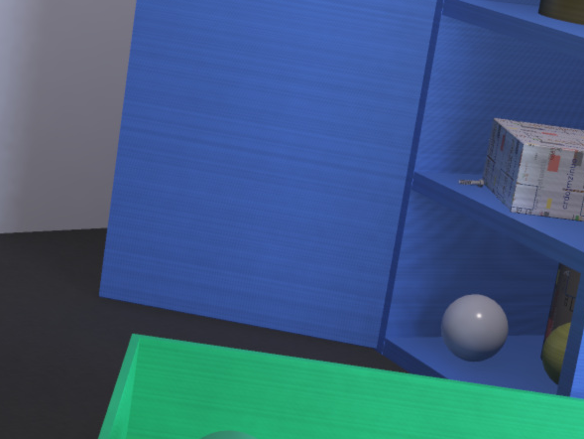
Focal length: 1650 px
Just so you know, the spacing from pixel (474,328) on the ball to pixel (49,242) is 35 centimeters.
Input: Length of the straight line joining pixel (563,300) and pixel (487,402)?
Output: 20.2 centimeters
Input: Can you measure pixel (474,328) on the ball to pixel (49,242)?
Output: 35 centimeters
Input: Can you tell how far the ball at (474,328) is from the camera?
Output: 102 centimeters
